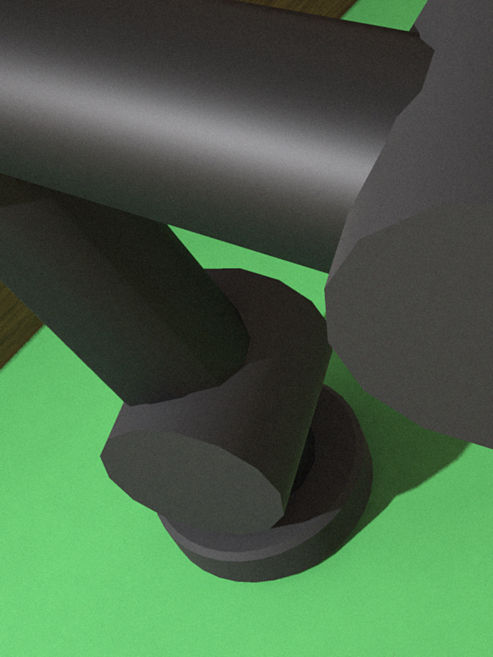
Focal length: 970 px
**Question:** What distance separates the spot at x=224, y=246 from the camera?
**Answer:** ~82.2 cm

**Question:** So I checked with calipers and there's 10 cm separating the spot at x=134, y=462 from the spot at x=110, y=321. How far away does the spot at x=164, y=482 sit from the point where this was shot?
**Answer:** ~55.4 cm

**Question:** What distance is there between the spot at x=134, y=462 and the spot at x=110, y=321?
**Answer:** 10 cm

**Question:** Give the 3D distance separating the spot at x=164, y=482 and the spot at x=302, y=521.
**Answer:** ~8.9 cm

